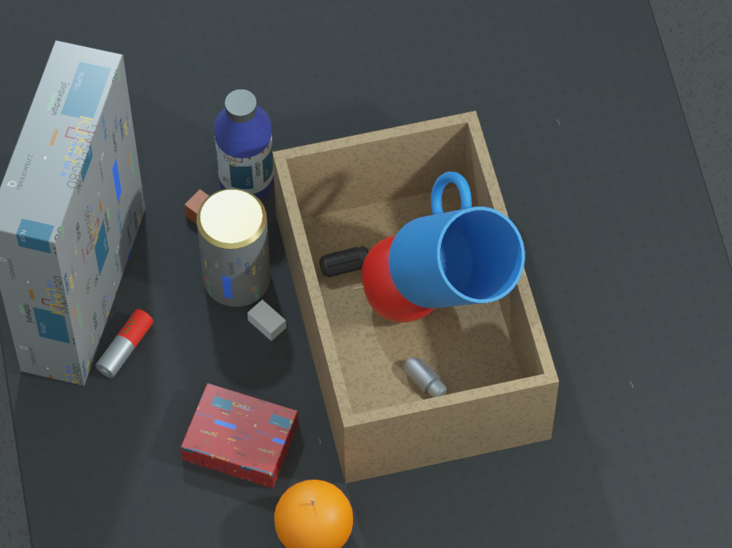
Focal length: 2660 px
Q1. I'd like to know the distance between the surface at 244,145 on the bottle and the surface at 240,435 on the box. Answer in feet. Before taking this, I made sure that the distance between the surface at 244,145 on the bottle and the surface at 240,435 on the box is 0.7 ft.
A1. 0.7

